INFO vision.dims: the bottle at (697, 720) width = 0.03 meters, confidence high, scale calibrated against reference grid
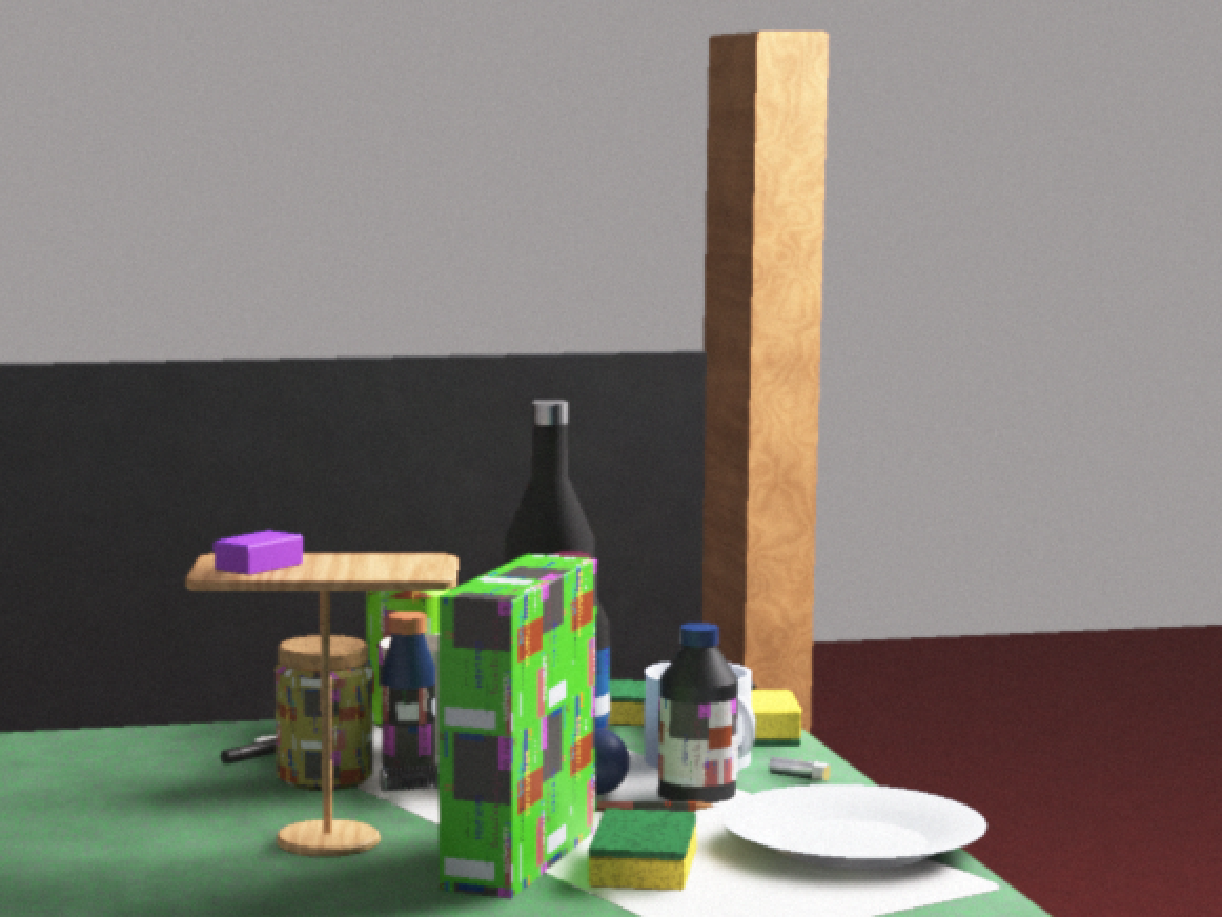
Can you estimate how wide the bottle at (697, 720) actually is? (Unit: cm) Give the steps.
Physical size = 3.0 cm (from the question)
So the width is 3.0 cm.
